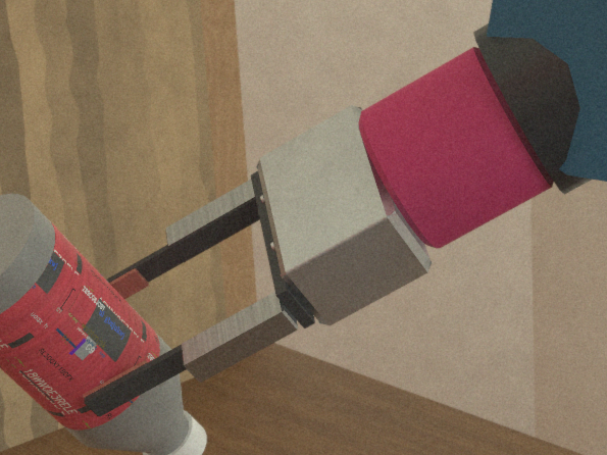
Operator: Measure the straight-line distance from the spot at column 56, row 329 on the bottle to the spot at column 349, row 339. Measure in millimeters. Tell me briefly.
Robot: About 2586 mm apart.
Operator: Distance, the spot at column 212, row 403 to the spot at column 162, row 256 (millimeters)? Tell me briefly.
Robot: Estimated: 665 mm.
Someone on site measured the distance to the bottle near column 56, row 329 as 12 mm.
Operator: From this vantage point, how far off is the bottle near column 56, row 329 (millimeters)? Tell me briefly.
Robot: 12 mm can't be right. It looks like about 652 mm.
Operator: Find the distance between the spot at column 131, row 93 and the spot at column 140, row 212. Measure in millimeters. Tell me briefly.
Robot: roughly 108 mm
